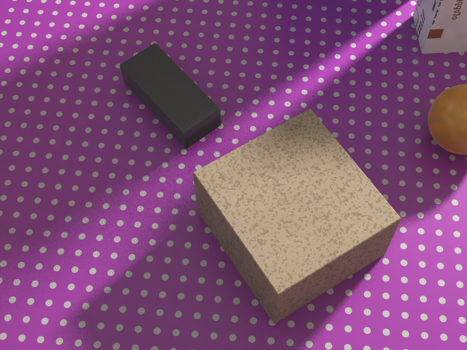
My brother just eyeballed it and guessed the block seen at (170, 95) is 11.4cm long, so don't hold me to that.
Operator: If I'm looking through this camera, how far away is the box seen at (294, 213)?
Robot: 65.7cm
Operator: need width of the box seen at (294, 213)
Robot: 15.5cm
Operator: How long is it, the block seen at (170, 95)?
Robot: 12.3cm
